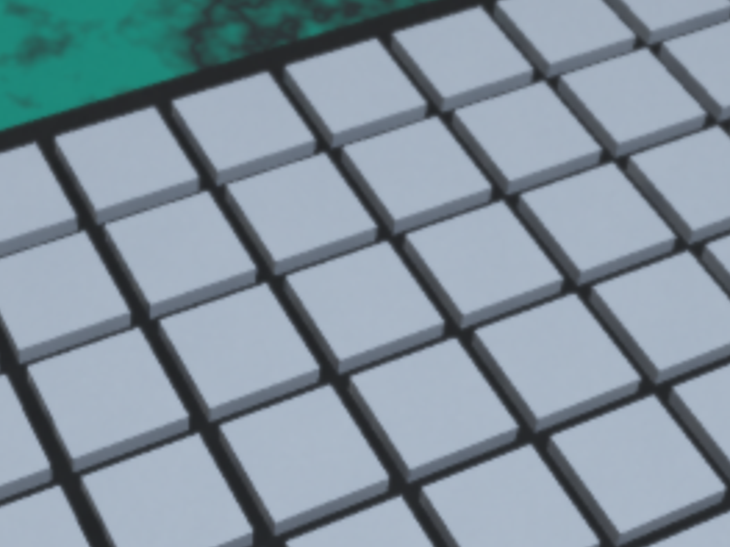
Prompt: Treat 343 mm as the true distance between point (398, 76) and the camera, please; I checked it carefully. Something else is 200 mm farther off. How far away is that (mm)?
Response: 543 mm

